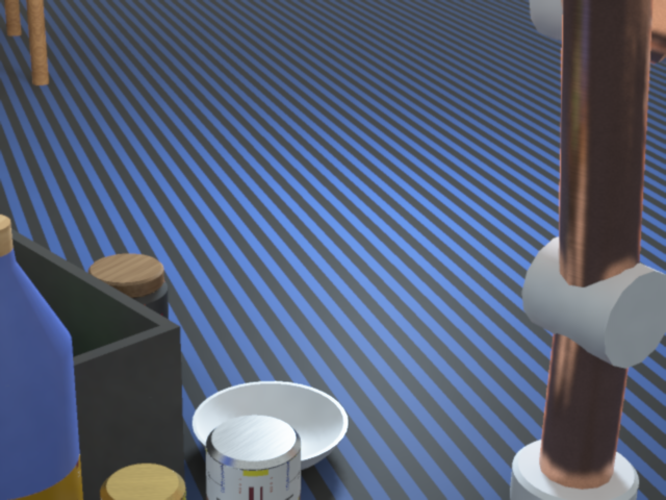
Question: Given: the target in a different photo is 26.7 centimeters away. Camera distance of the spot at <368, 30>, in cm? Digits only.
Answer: 250

